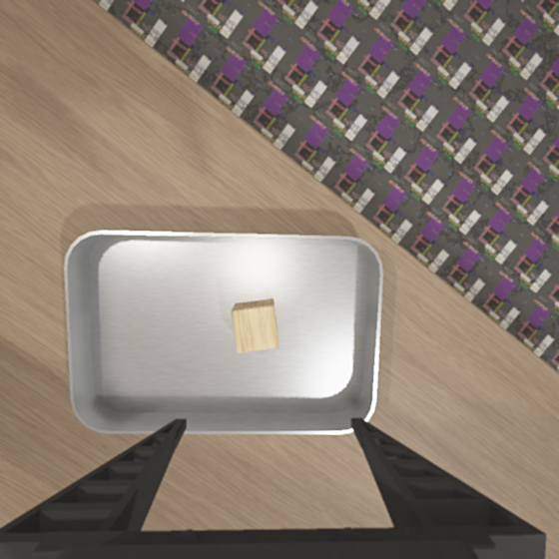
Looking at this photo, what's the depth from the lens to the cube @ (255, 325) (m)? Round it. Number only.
0.3

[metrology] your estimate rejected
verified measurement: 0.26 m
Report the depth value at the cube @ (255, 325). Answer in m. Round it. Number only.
0.26

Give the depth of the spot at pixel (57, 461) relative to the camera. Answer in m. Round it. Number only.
0.31

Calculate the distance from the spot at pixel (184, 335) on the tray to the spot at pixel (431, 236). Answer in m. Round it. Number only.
1.03

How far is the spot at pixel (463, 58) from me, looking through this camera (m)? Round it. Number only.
1.05

